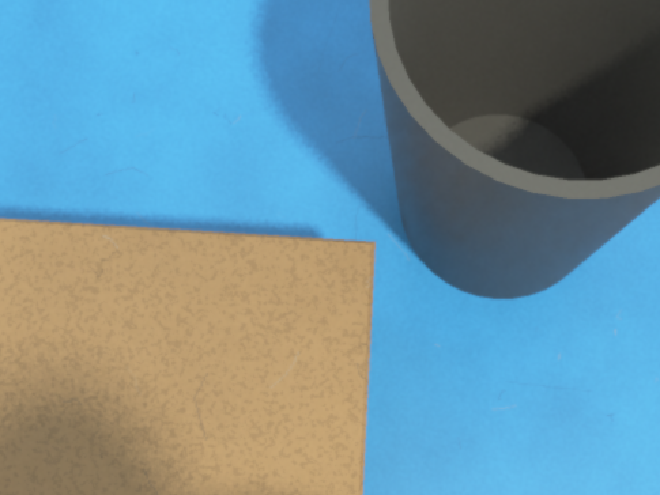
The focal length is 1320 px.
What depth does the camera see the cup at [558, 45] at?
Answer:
Estimated at 27.7 cm.
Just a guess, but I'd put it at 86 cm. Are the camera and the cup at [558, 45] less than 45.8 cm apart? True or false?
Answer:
true
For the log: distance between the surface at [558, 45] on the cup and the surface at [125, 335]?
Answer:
About 10.8 cm, straight-line.
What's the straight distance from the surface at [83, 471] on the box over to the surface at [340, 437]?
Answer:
About 4.6 cm apart.
